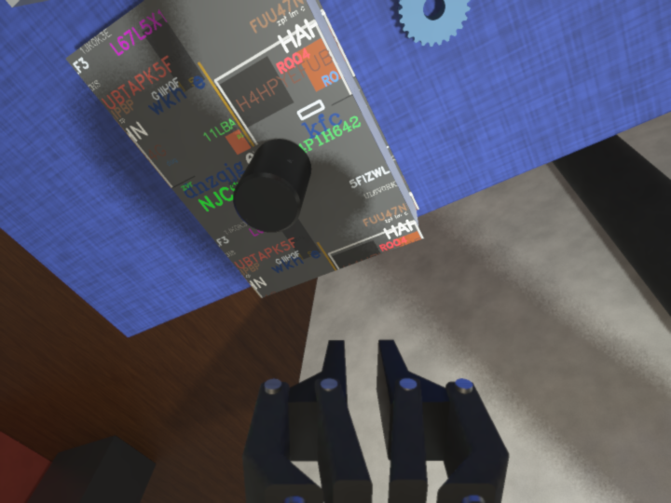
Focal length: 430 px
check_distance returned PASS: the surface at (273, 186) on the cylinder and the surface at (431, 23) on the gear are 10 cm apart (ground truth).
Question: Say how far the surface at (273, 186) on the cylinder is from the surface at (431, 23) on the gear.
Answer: 10 cm.

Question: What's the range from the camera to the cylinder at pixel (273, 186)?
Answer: 17.6 cm.

